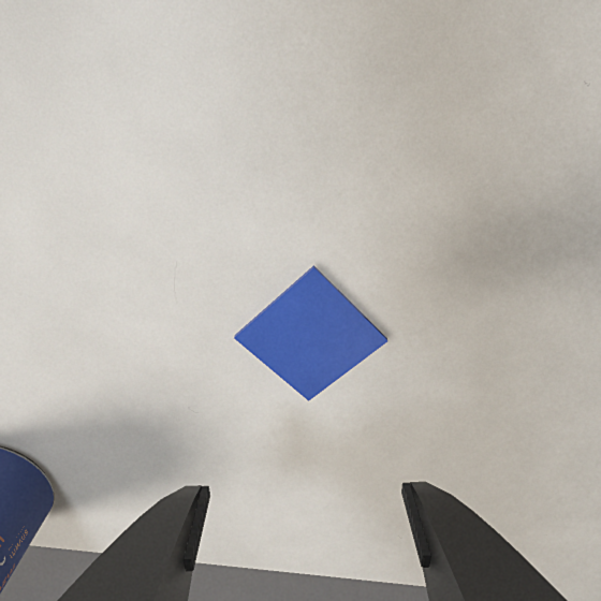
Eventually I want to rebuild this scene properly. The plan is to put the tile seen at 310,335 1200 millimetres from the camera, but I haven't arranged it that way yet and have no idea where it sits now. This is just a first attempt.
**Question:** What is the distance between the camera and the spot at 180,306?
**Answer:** approx. 220 millimetres

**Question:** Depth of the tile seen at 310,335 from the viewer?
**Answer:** approx. 224 millimetres

